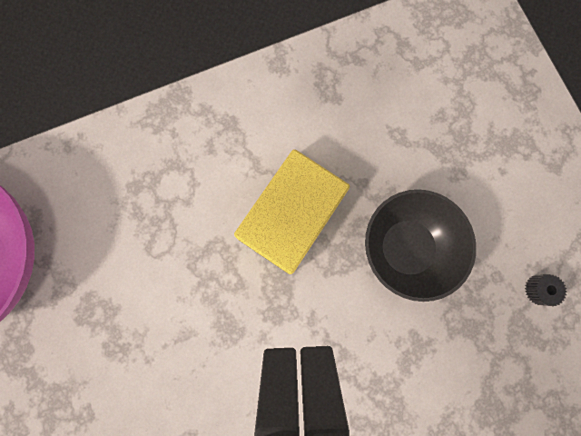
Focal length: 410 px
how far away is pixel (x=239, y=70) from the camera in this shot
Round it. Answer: approx. 41 cm
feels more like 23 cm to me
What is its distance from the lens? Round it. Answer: approx. 41 cm
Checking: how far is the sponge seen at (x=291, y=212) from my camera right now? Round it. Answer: approx. 36 cm
